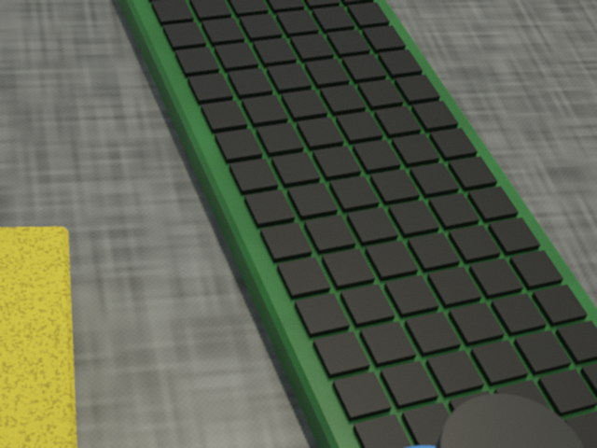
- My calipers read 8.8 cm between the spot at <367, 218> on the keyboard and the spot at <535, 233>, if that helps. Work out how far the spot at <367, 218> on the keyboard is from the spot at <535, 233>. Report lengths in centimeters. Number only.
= 8.8
